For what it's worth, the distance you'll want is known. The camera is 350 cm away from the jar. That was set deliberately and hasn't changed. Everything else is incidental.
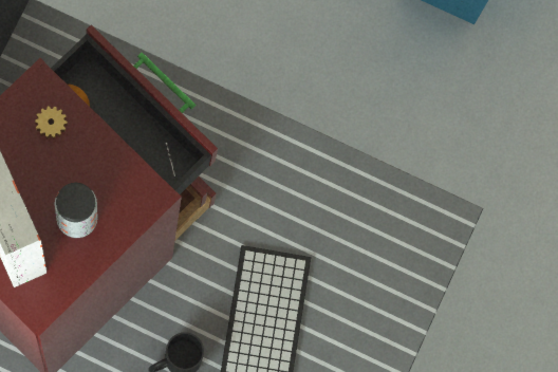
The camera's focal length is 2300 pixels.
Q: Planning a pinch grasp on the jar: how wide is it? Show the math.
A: Depth = 350.0 cm (as stated)
Endpoints: (55, 210), (96, 210)
Size in the image = 96 - 55 = 41 px
Real size = depth × size in the image / focal length = 350.0 × 41 / 2300 = 6.2 cm
